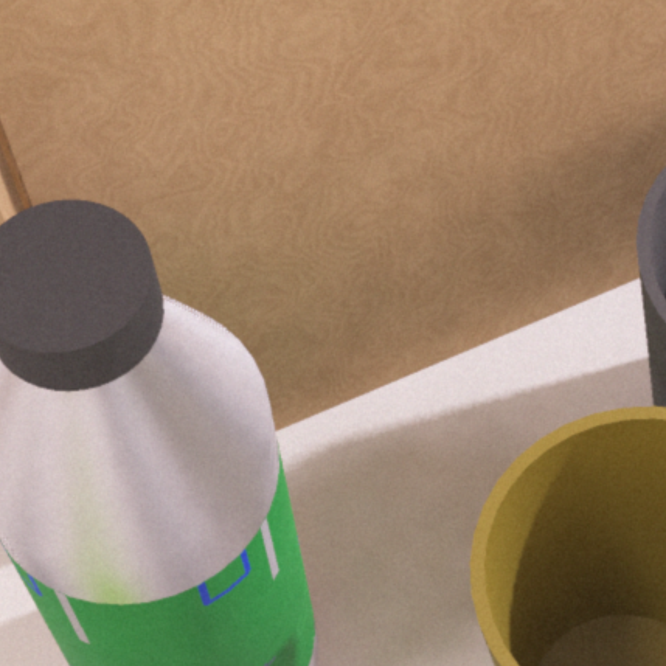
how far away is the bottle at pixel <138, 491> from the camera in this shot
0.33 m.
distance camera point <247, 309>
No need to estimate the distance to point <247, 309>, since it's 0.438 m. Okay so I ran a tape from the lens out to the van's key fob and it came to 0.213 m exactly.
0.438 m.
